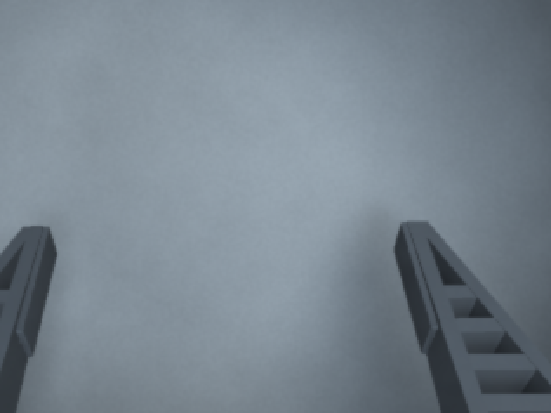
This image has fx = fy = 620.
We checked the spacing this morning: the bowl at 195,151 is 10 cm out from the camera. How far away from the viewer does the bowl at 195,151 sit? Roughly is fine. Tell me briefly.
From what you told me, 10 cm.
